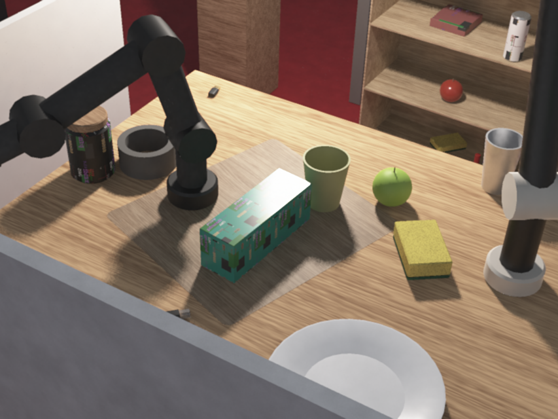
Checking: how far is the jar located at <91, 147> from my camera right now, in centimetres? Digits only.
141
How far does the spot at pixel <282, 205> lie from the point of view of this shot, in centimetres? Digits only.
130.7
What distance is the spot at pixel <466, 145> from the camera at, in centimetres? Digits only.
283.7
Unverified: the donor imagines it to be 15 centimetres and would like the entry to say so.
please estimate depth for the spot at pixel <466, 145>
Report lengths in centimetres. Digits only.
283.7
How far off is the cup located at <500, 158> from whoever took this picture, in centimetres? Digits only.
141.2
